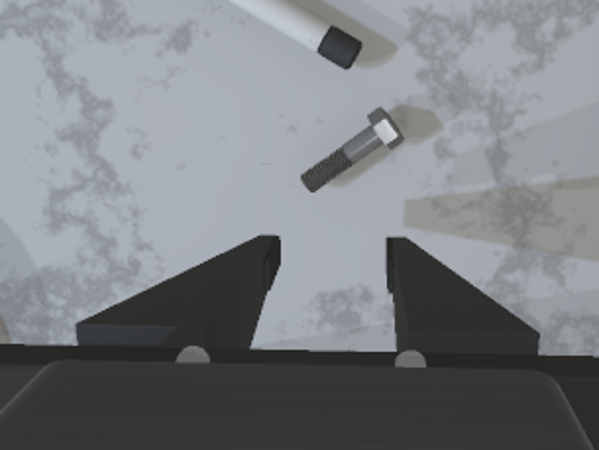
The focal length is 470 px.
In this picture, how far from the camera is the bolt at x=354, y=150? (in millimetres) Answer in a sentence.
The bolt at x=354, y=150 is at a depth of 153 mm.

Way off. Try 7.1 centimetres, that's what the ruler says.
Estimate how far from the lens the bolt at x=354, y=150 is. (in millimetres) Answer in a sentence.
The camera is separated from the bolt at x=354, y=150 by 71 mm.

